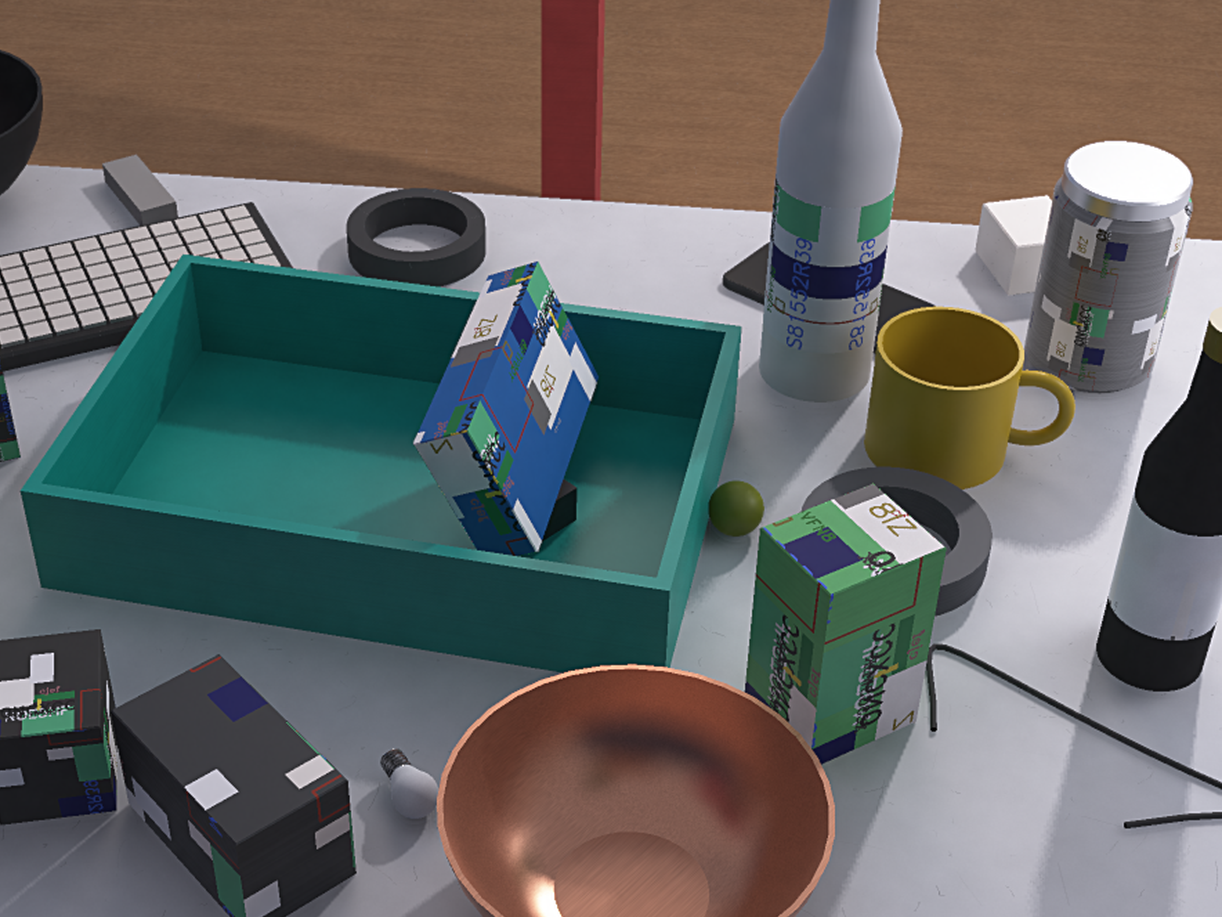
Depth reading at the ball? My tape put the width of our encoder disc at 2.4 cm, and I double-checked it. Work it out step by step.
Actual size: about 3.3 cm
Edges: (708, 508), (763, 508)
Apparent size = 763 - 708 = 55 px
Focal length: about 1980 px
Distance from the camera = focal length * actual size / apparent size = 1980 * 3.3 / 55 = 118.8 cm
